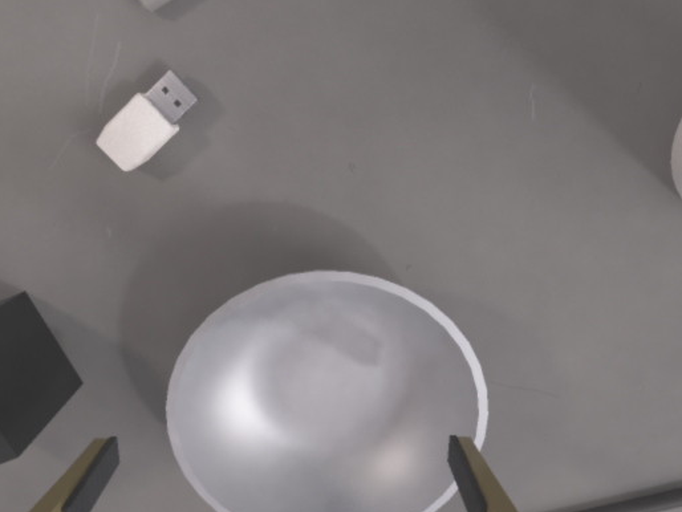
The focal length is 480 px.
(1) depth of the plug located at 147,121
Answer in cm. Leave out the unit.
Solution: 15
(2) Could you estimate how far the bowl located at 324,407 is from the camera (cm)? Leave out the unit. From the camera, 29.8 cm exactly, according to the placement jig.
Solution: 29.8
